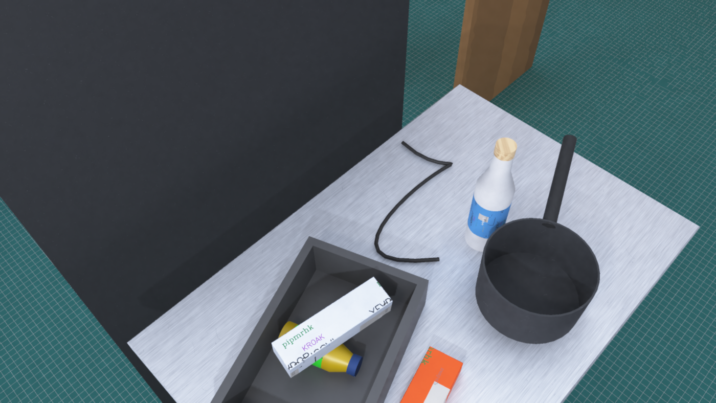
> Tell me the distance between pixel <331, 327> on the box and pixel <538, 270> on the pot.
roughly 0.37 m
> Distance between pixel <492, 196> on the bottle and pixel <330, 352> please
Just about 0.33 m.
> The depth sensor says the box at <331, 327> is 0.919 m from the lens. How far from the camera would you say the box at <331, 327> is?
The depth is 0.919 m.
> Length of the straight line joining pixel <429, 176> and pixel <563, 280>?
Straight line: 0.326 m.
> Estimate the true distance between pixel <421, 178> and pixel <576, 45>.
1.883 m
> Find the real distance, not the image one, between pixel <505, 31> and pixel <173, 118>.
It comes to 1.58 m.
